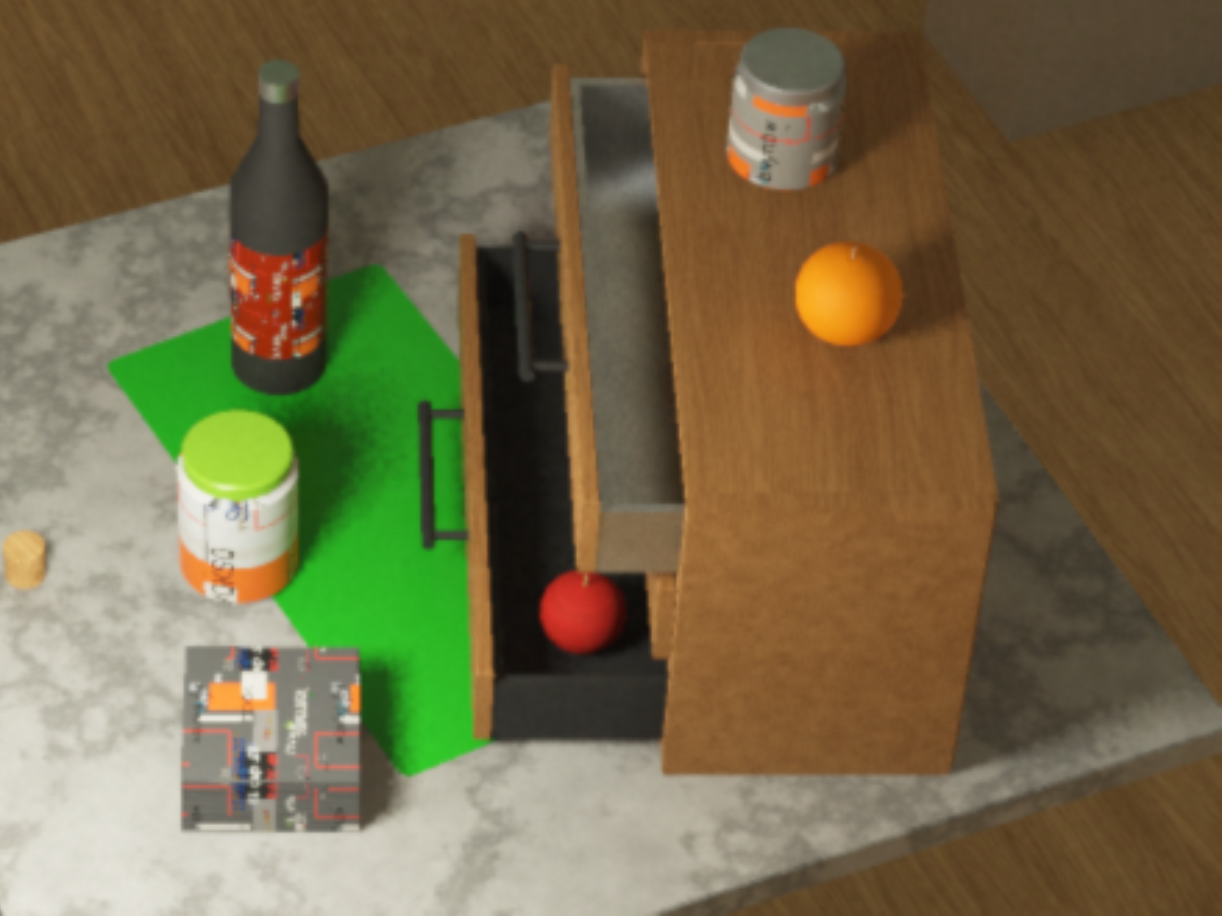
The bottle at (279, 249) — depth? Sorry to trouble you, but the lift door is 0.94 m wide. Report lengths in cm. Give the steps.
True span ≈ 7.4 cm
Opposite edges: (229, 226), (327, 226)
Span in the image = 327 - 229 = 98 px
Focal length ≈ 4070 px
Depth = focal length × true span / span in the image = 4070 × 7.4 / 98 = 307.3 cm
